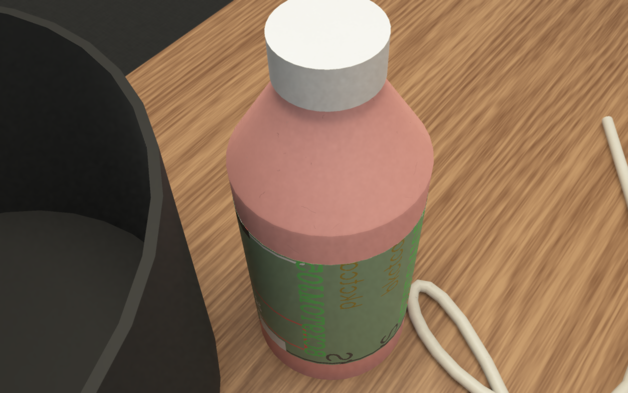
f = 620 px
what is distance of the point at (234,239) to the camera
0.282 metres
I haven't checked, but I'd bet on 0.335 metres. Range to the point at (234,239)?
0.282 metres
